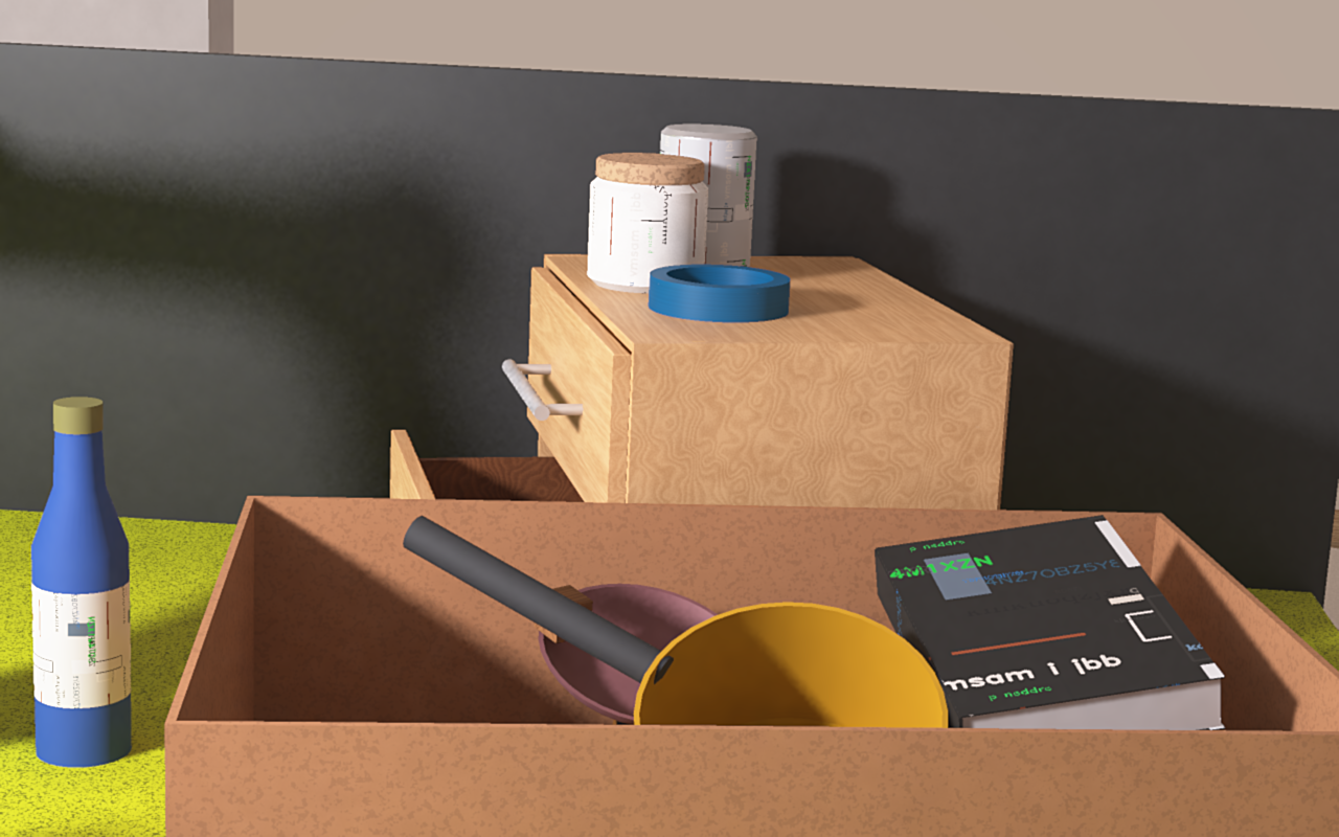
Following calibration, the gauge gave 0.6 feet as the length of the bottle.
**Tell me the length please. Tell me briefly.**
0.6 feet.

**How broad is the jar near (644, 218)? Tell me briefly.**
0.2 feet

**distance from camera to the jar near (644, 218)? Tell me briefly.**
It's 4.1 feet away.

